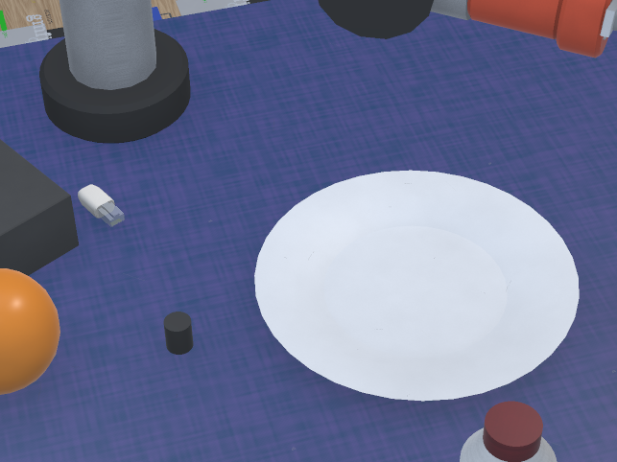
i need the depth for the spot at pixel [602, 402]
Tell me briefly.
35.3 inches, roughly.

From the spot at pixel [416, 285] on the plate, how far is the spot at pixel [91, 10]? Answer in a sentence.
My estimate is 11.8 inches.

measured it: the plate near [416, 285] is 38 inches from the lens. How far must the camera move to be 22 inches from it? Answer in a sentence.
It works out to 16 inches.

